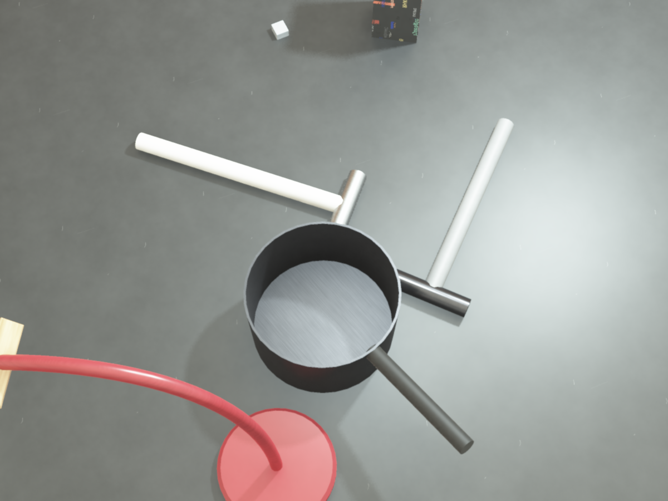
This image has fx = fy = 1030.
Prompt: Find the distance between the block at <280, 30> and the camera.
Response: 159 centimetres

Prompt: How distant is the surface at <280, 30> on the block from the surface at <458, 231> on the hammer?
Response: 44 centimetres

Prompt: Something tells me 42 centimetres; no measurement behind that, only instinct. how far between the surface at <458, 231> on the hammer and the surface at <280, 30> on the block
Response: 44 centimetres

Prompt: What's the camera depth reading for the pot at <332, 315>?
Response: 141 centimetres

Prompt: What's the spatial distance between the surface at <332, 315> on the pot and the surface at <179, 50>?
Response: 50 centimetres

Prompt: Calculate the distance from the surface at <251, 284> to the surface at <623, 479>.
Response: 54 centimetres

